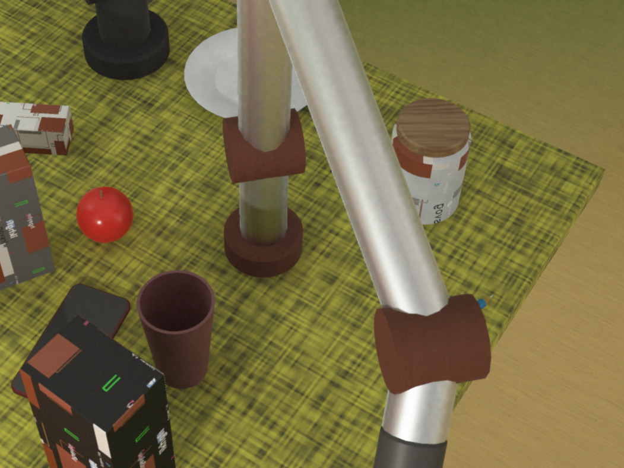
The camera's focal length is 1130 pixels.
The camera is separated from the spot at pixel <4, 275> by 46.3 inches.
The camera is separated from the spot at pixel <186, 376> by 43.4 inches.
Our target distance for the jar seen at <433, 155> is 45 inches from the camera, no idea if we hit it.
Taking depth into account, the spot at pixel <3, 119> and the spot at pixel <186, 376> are 16 inches apart.
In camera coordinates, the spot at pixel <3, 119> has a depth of 51 inches.
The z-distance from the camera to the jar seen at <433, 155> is 46.4 inches.
